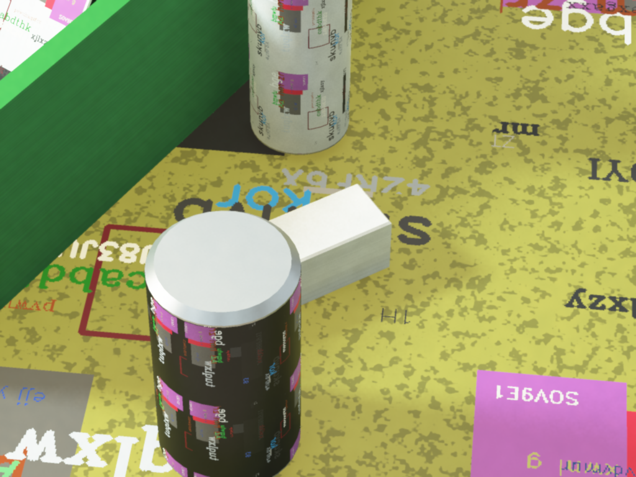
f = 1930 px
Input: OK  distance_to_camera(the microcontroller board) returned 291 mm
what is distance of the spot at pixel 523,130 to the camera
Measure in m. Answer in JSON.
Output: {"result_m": 1.046}
